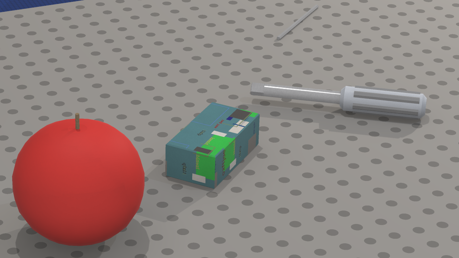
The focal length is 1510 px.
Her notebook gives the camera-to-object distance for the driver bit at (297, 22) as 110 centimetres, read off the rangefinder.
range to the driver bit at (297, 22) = 110 centimetres
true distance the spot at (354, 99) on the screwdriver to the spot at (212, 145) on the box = 12.4 centimetres
